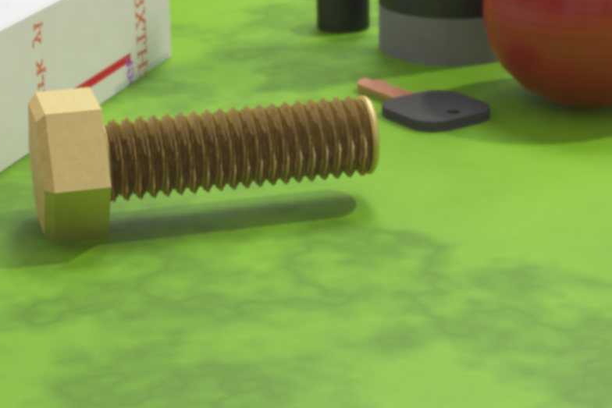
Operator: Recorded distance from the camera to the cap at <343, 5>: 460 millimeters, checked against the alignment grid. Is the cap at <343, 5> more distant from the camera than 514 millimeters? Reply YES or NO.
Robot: NO
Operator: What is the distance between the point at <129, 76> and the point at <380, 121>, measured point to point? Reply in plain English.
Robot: Straight line: 68 millimeters.
